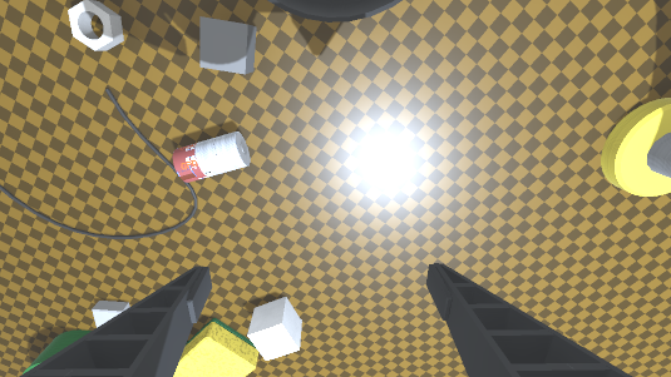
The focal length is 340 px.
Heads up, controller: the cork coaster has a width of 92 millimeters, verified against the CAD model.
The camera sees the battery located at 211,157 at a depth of 293 millimeters.
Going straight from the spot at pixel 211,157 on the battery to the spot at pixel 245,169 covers 45 millimeters.
